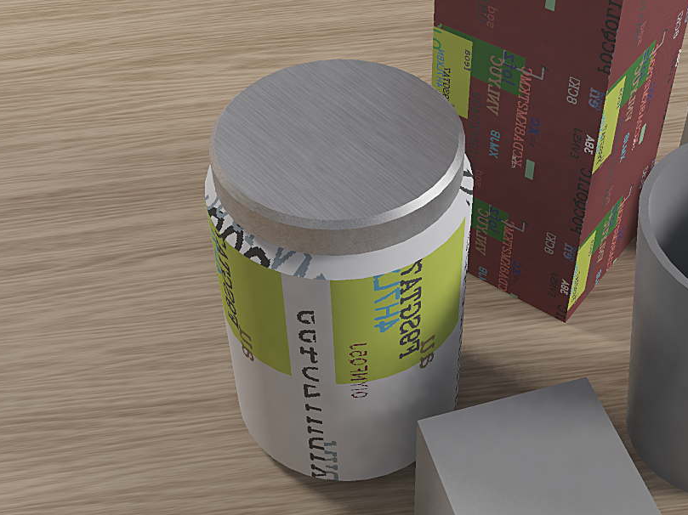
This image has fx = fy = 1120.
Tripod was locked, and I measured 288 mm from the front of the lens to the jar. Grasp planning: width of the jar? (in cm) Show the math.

Distance = 28.8 cm (as stated)
Edge pixels: (216, 264), (466, 274)
Size in the image = √((466 − 216)² + (274 − 264)²) = 250 px
Real size = distance × size in the image ÷ focal length = 28.8 × 250 ÷ 1120 = 6.4 cm
